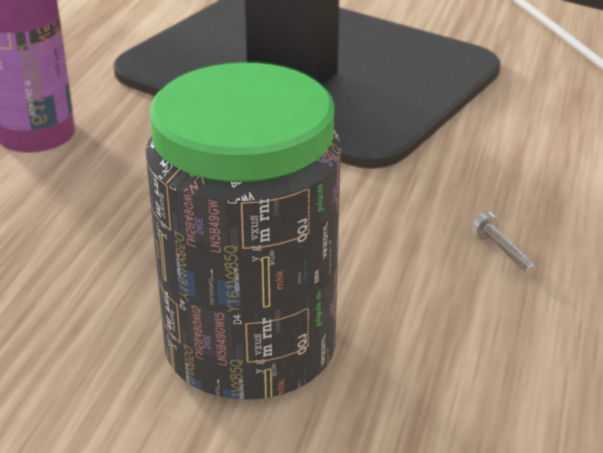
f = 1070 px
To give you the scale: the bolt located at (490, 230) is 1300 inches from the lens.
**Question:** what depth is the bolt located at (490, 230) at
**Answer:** 1300 inches can't be right. It looks like about 21.7 inches.

